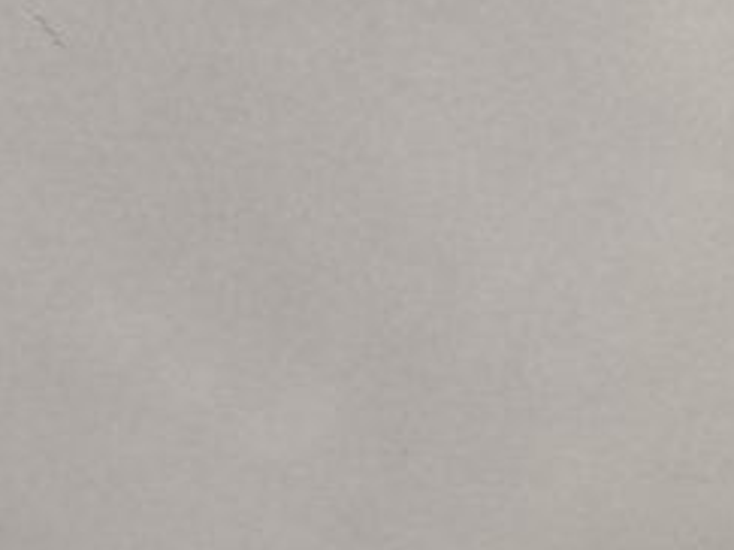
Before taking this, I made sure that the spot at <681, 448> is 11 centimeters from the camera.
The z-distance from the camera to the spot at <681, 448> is 11 centimeters.
